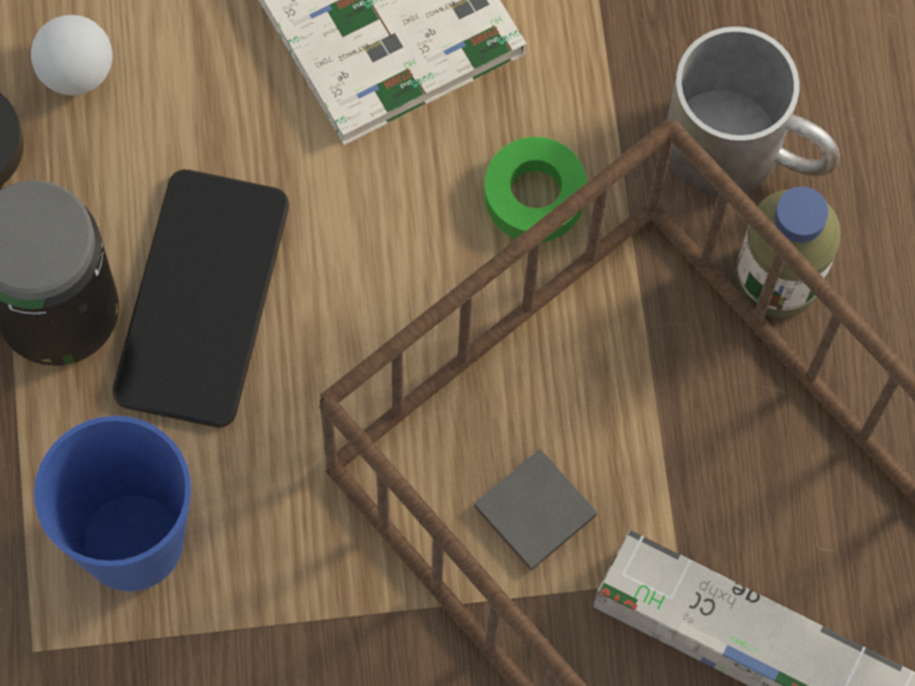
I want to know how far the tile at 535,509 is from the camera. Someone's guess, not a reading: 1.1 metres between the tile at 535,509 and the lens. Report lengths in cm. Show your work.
Actual size ≈ 5.2 cm
Edge pixels: (503, 538), (568, 480)
Size in pixels = √((568 − 503)² + (538 − 480)²) = 87 px
Focal length ≈ 2810 px
Distance = focal length × actual size / size in pixels = 2810 × 5.2 / 87 = 168.0 cm
